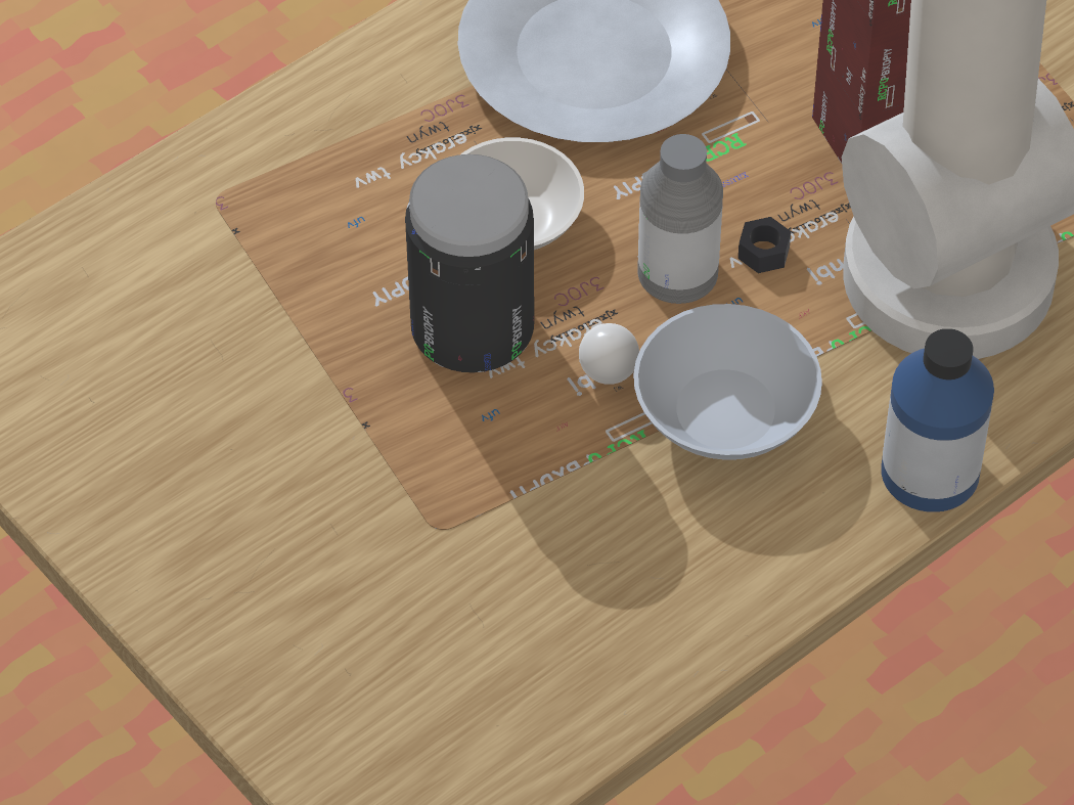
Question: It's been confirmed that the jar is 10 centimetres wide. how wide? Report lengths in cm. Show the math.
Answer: True size = 10.0 cm (as stated)
There's nothing to calculate: the width is 10.0 cm.
